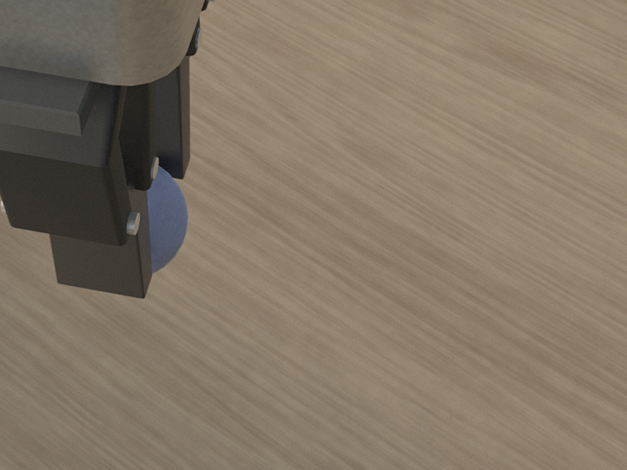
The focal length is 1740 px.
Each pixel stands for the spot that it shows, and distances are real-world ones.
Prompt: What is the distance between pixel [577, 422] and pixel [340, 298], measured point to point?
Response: 0.242m

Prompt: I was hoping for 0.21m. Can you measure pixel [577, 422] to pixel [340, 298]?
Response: 0.242m

